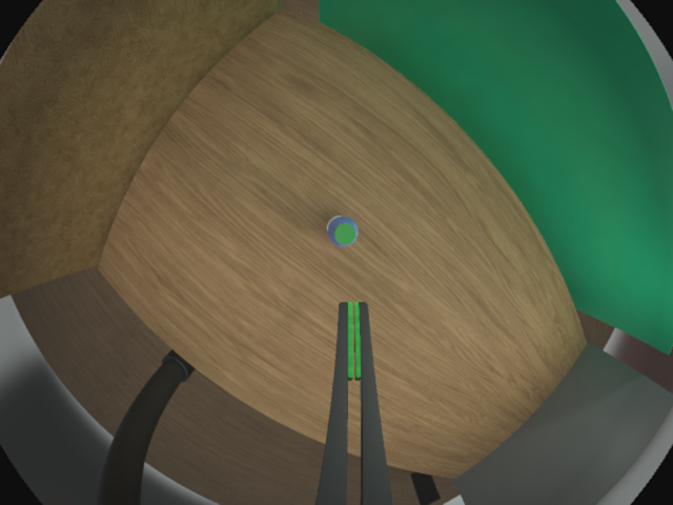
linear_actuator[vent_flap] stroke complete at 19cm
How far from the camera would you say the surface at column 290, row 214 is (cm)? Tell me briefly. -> Close to 47.3cm.
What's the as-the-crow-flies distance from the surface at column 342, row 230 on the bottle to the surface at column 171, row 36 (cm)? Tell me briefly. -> Somewhere around 51.2cm.
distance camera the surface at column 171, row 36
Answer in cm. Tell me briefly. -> Roughly 24.8cm from the viewpoint.
